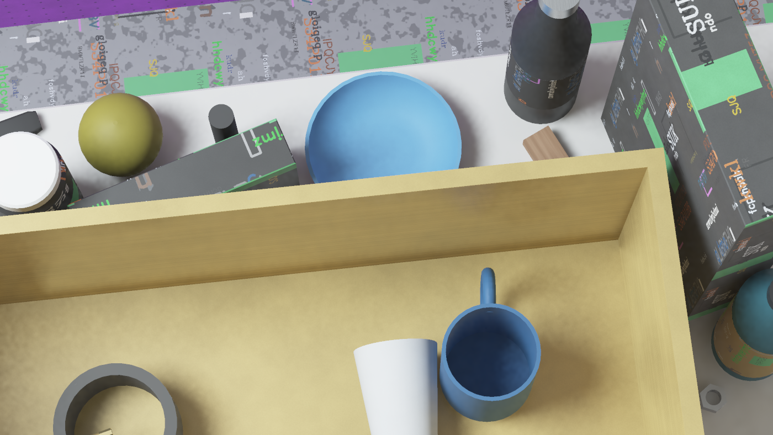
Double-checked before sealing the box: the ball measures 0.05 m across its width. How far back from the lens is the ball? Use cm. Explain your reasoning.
True size ≈ 5.0 cm (as stated)
Edges: (90, 105), (150, 164)
Apparent size = √((150 − 90)² + (164 − 105)²) = 84 px
Focal length ≈ 2210 px
Distance from the camera = focal length × true size ÷ apparent size = 2210 × 5.0 ÷ 84 = 131.5 cm
